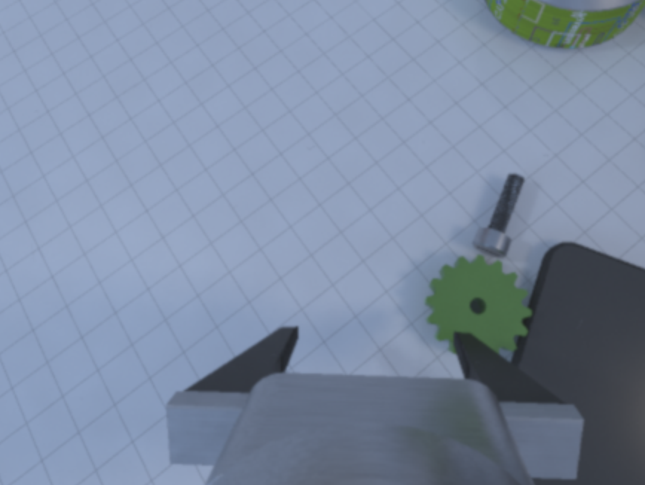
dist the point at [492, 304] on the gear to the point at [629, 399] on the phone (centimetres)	6
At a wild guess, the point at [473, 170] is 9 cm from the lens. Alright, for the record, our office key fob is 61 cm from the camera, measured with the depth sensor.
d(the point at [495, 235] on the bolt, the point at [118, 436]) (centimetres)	18
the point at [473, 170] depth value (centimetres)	18
